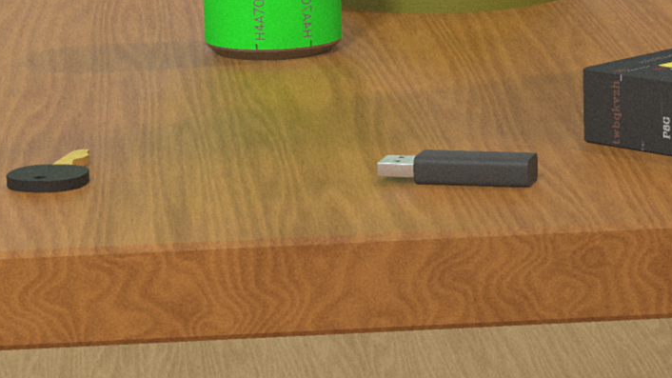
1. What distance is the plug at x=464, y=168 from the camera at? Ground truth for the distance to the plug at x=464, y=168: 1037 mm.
1037 mm
